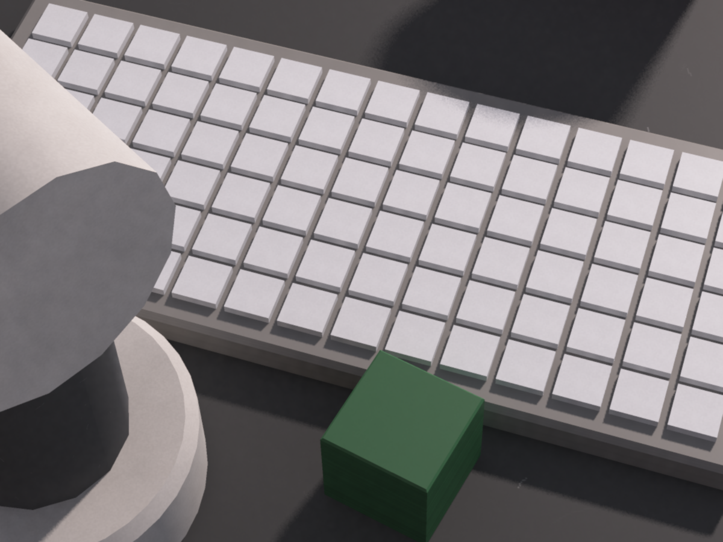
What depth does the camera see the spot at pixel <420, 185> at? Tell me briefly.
Roughly 61 cm.
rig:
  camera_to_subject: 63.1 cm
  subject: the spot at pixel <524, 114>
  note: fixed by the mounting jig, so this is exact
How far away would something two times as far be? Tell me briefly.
Going by the figure you gave, it's 126.2 cm.
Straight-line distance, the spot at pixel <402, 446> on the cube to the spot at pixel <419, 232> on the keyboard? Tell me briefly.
Straight line: 9.8 cm.
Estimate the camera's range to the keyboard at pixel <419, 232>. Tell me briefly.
That's 59.8 cm.
